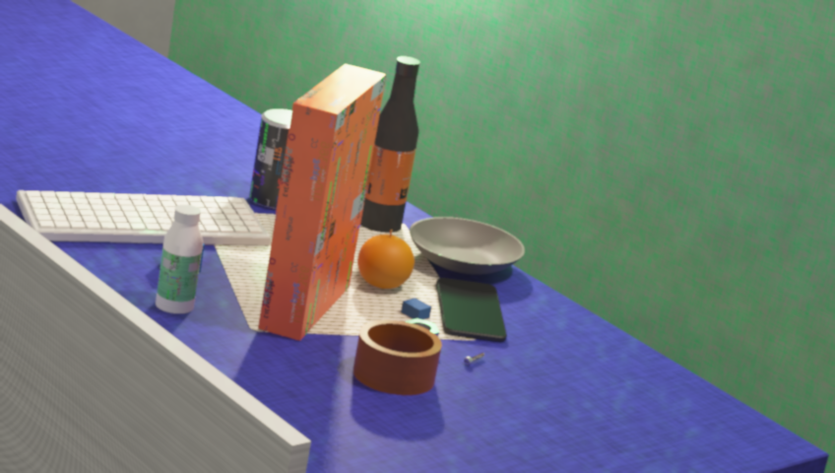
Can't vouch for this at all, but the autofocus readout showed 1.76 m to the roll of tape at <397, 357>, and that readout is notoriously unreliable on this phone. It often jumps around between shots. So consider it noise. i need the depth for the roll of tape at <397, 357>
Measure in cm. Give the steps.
True size ~ 9.1 cm
Edges: (357, 349), (437, 365)
Apparent size = sqrt((437 - 357)**2 + (365 - 349)**2) = 82 px
Focal length ~ 2040 px
Distance from the camera = focal length * true size / apparent size = 2040 * 9.1 / 82 = 226.4 cm
